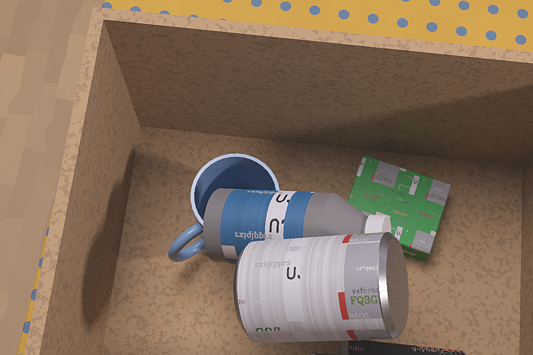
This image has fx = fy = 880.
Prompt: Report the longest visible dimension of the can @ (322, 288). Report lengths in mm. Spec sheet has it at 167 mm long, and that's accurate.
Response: 167 mm

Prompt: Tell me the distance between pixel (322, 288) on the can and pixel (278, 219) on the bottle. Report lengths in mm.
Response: 127 mm

